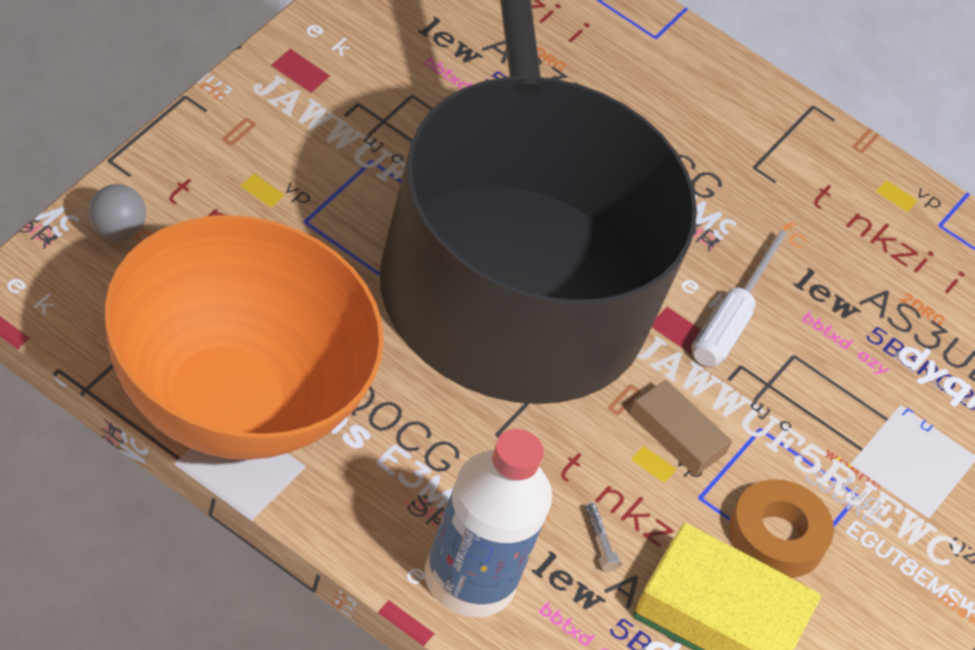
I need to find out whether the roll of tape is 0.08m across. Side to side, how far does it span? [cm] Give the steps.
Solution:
Depth ≈ 206.3 cm
Endpoints: (739, 501), (827, 548)
Size in pixels = √((827 − 739)² + (548 − 501)²) = 100 px
Focal length ≈ 3090 px
True size = depth × size in pixels / focal length = 206.3 × 100 / 3090 = 6.7 cm
